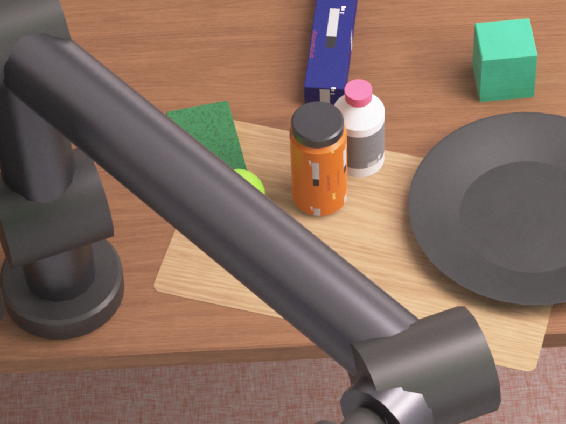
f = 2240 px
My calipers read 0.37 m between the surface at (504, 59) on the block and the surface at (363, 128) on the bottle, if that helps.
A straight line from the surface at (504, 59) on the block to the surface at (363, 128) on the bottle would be 0.37 m long.
